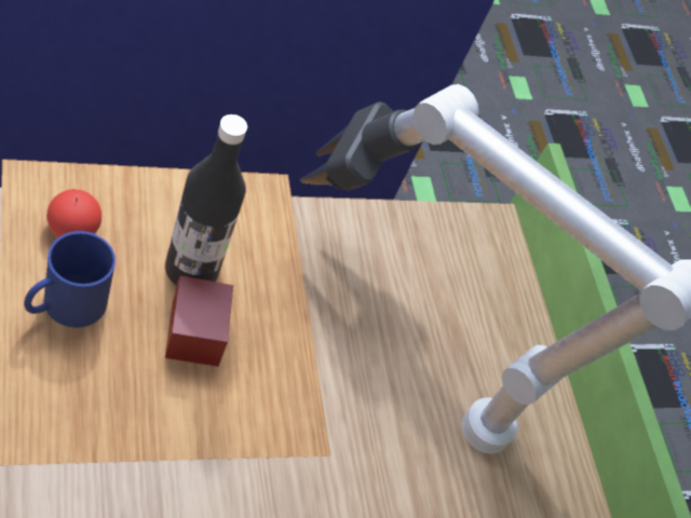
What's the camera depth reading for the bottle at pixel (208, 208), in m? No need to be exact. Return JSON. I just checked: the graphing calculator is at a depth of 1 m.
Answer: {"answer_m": 1.3}
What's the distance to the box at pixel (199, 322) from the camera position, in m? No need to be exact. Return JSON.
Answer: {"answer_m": 1.4}
